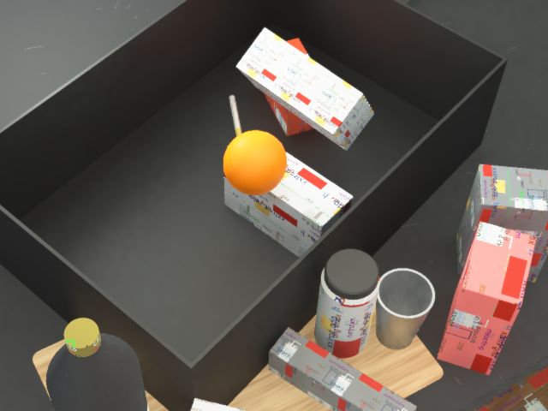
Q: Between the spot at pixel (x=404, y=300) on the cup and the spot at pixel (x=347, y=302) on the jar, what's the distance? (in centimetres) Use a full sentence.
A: The vector from the spot at pixel (x=404, y=300) on the cup to the spot at pixel (x=347, y=302) on the jar has a length of 13.9cm.
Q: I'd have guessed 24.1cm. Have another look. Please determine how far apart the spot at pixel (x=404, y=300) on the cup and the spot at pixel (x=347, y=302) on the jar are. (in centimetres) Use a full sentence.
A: The spot at pixel (x=404, y=300) on the cup and the spot at pixel (x=347, y=302) on the jar are 13.9cm apart.
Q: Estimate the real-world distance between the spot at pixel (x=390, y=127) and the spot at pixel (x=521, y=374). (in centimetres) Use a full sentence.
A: The distance from the spot at pixel (x=390, y=127) to the spot at pixel (x=521, y=374) is 41.6cm.
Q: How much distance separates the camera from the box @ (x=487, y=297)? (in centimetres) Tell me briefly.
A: The box @ (x=487, y=297) sits 99.4cm from the camera.
